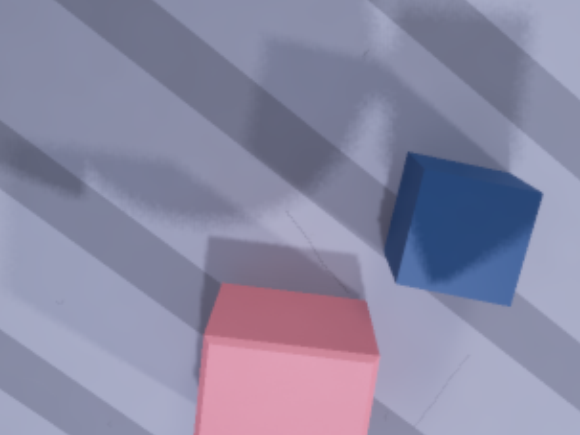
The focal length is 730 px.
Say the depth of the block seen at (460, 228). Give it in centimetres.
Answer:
17 cm
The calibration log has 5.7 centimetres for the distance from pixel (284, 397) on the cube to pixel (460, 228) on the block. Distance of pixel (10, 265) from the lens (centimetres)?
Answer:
20.5 cm
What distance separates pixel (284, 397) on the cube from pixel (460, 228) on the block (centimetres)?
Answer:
5.7 cm
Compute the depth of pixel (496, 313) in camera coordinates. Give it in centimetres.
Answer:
20.5 cm
